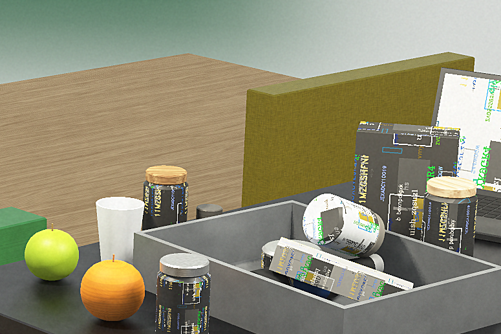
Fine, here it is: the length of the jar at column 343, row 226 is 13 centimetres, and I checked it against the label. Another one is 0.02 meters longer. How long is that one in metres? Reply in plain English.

It works out to 0.15 meters.

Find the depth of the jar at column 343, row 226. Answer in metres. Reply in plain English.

The distance from the camera to the jar at column 343, row 226 is 3.03 meters.

